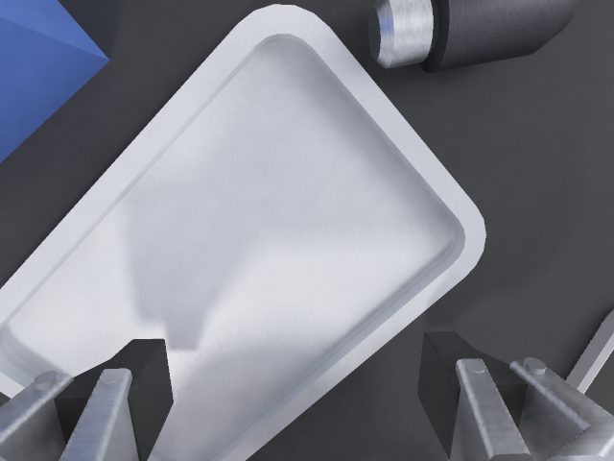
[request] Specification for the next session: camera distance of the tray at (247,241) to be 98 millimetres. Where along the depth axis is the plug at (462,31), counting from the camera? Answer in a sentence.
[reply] Its depth is about 78 millimetres.
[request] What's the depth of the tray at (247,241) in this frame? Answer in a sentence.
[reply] The depth is 107 millimetres.
